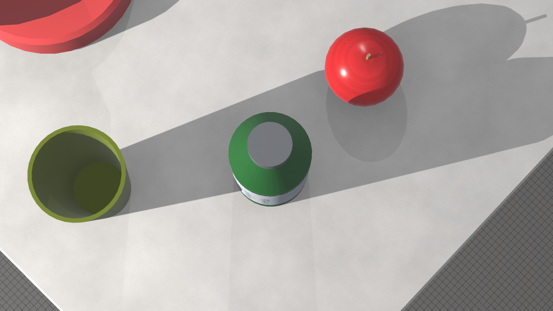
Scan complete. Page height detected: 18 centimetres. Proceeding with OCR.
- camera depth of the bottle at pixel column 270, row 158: 63.8 centimetres.
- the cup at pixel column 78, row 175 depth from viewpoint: 76.5 centimetres.
